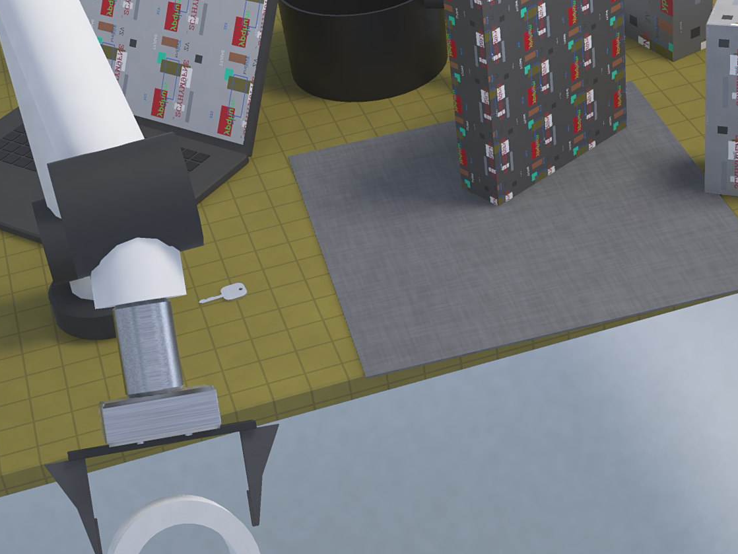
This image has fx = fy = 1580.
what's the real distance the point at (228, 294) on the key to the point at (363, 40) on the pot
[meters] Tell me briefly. Estimated: 0.4 m.
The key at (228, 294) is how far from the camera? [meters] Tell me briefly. 1.58 m from the camera.
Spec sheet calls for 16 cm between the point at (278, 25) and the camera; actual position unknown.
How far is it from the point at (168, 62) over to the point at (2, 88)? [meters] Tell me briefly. About 0.29 m apart.
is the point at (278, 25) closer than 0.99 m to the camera no
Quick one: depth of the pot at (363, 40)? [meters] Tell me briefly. Looks like 1.82 m.
